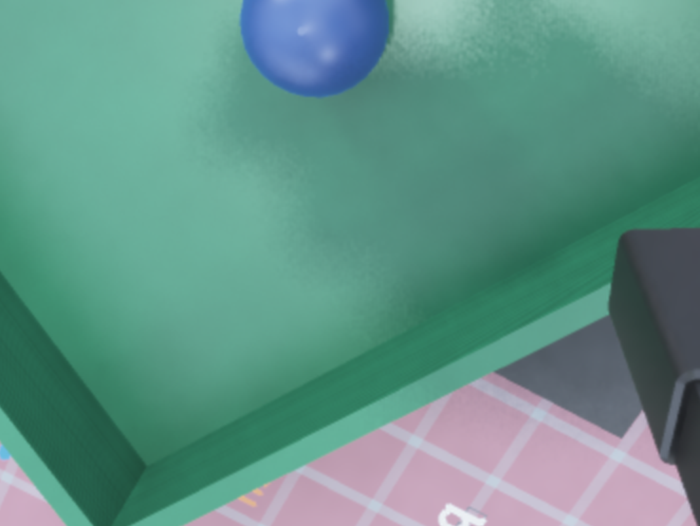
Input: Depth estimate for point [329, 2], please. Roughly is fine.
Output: The camera is separated from point [329, 2] by 7 inches.
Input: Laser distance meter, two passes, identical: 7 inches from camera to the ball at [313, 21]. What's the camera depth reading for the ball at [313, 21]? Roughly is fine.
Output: In camera coordinates, the ball at [313, 21] has a depth of 7 inches.
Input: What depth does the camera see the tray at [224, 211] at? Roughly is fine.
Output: The camera sees the tray at [224, 211] at a depth of 9 inches.
